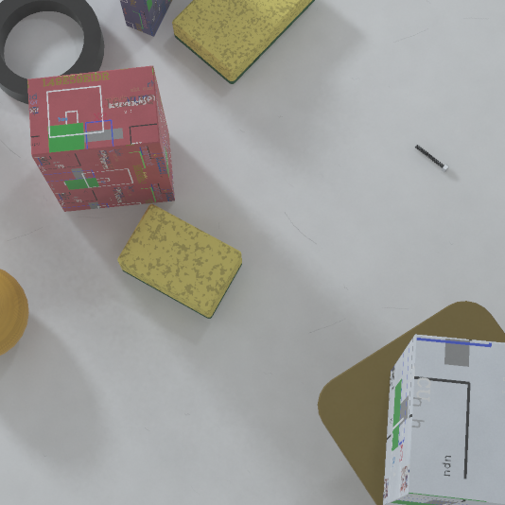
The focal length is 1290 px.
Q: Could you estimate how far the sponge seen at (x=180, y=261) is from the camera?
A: 104.4 cm
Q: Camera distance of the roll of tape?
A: 114.9 cm
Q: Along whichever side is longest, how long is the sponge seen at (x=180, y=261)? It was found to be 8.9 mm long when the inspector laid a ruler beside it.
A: Roughly 8.9 cm. The 8.9 mm figure must have the wrong number or unit.
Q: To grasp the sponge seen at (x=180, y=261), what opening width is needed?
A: 5.9 cm
